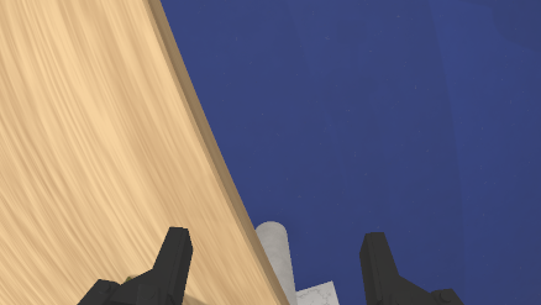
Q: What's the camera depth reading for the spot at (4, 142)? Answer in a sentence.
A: The camera is 17.9 cm from the spot at (4, 142).
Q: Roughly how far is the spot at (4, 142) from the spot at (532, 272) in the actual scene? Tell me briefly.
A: approx 163.4 cm
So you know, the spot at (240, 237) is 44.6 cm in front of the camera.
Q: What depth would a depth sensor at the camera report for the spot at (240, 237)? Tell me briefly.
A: 44.6 cm.
